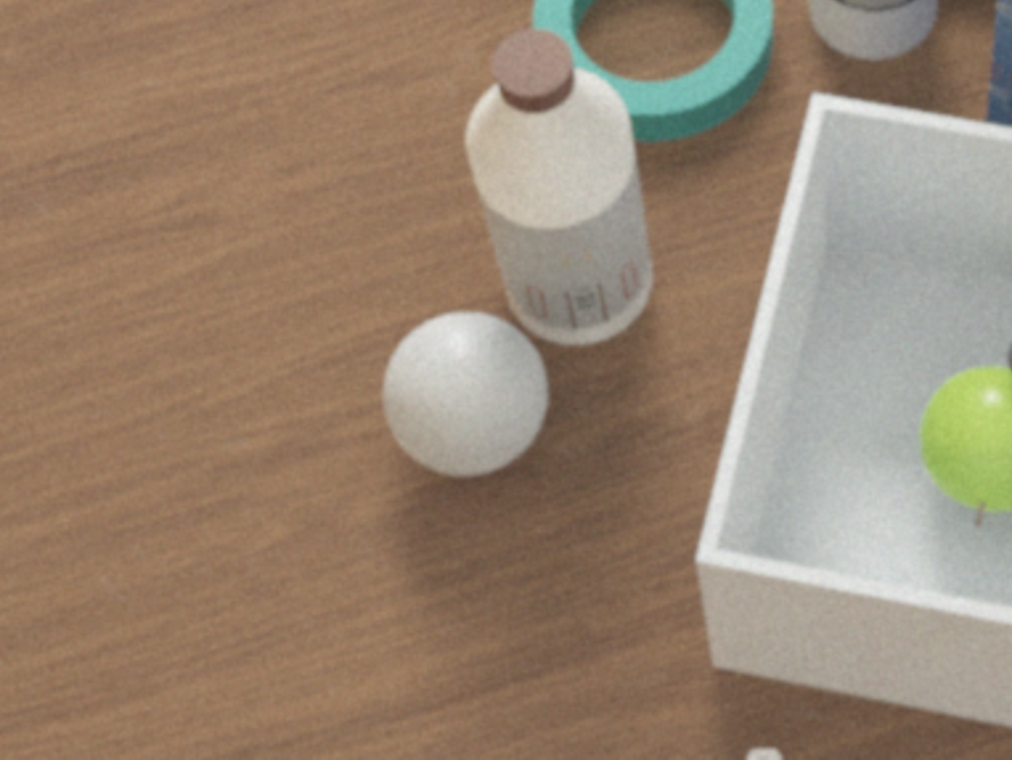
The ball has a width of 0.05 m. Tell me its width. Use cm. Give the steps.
Physical size = 5.0 cm (as stated)
No estimate is needed, so the answer is 5.0 cm.
